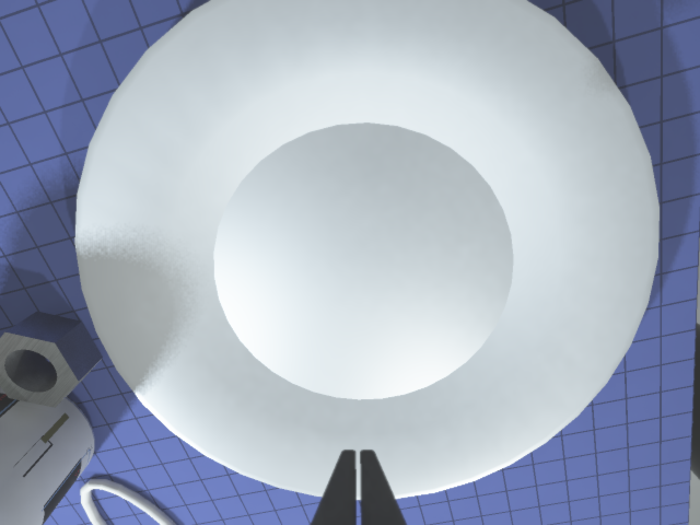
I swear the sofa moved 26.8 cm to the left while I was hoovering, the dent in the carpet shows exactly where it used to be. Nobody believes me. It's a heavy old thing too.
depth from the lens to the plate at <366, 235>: 18.5 cm.
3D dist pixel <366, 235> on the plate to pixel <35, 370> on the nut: 18.2 cm.
